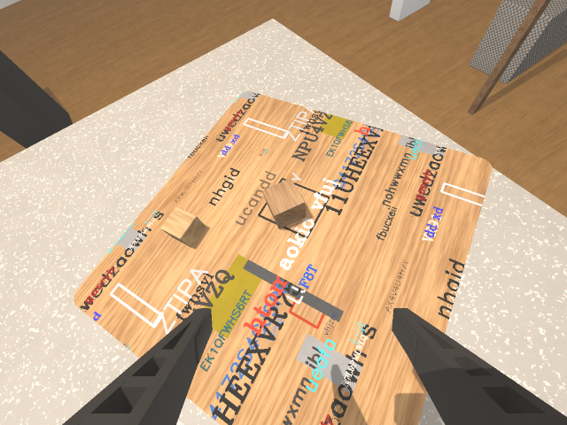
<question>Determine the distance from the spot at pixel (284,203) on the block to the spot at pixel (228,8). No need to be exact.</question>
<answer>About 106 inches.</answer>
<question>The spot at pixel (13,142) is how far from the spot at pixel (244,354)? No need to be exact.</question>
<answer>About 98 inches.</answer>
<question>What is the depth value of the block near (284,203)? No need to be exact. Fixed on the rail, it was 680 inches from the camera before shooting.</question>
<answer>That 680 inches doesn't fit this picture. I'd estimate 14 inches.</answer>
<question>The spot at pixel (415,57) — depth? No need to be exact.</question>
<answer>About 67 inches.</answer>
